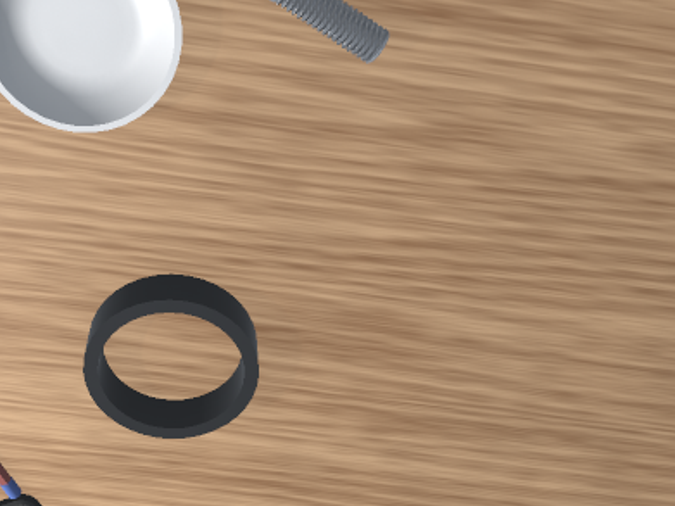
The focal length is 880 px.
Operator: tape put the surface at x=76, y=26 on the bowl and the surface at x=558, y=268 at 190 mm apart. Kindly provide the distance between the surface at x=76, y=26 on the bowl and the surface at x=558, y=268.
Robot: 190 mm
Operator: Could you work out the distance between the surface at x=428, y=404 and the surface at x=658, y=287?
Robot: Around 95 mm
